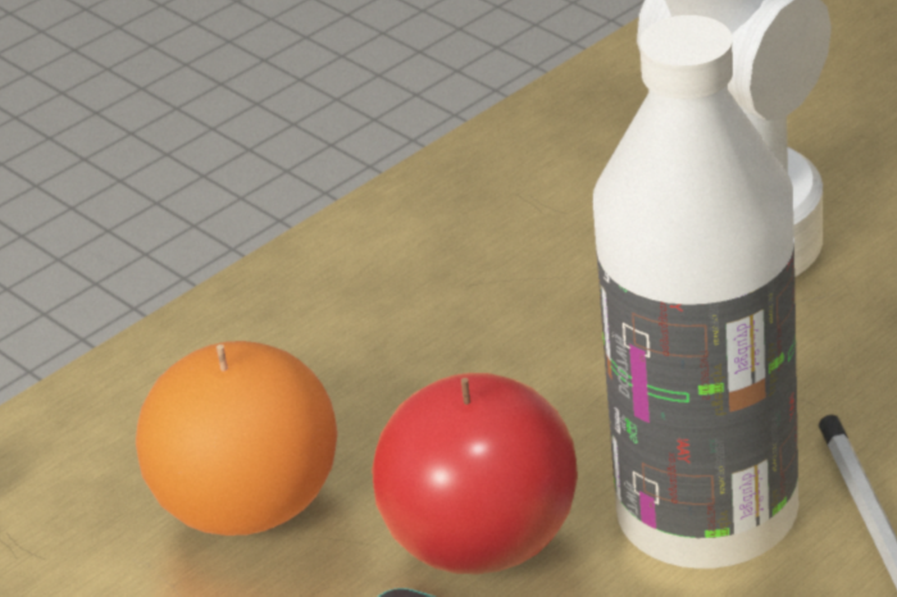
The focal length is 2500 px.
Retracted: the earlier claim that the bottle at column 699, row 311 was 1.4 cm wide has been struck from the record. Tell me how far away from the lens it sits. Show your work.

True size ≈ 6.6 cm
Edges: (600, 294), (794, 289)
Size in pixels = sqrt((794 - 600)^2 + (294 - 289)^2) = 194 px
Depth = focal length * true size / size in pixels = 2500 * 6.6 / 194 = 85.1 cm
